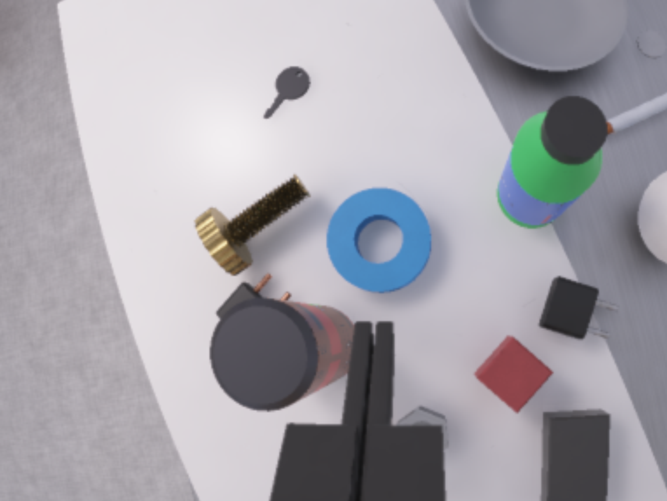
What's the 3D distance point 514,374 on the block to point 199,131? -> 288 mm
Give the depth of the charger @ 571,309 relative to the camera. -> 332 mm
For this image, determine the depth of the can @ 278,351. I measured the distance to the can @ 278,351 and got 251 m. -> It looks closer to 251 mm, so I'd double-check that 251 m.
